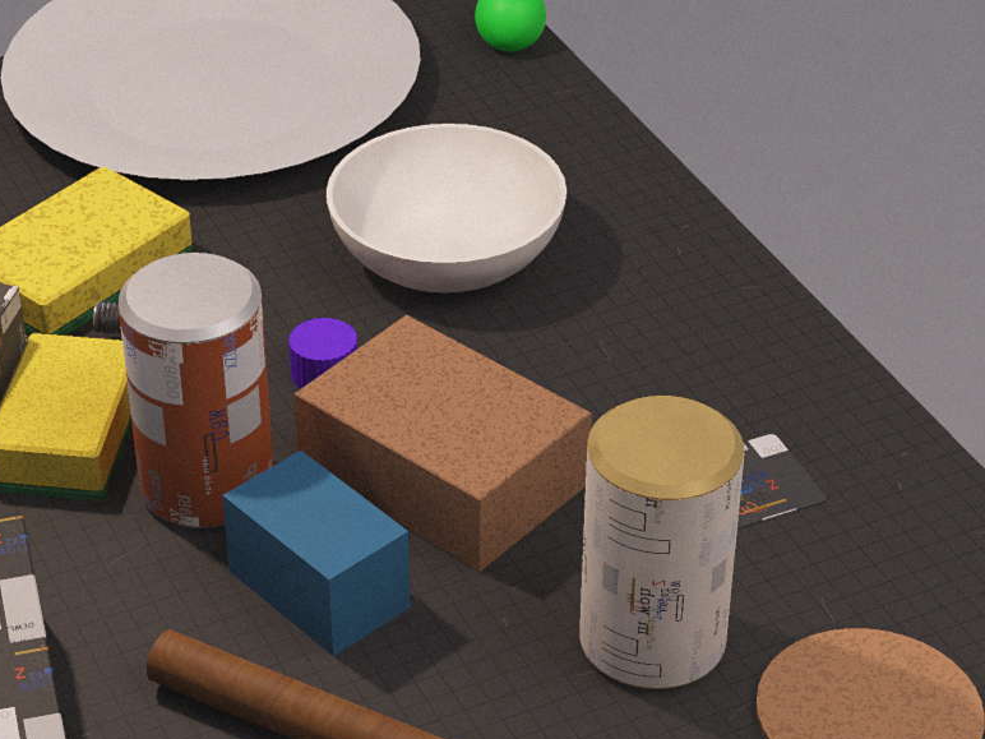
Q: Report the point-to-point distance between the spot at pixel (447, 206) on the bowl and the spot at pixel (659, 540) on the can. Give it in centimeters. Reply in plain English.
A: About 38.7 cm, straight-line.
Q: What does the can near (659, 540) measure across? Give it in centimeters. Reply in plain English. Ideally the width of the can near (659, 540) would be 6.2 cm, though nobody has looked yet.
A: About 6.5 cm across.
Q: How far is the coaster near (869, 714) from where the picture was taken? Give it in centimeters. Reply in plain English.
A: Approximately 109.4 cm.
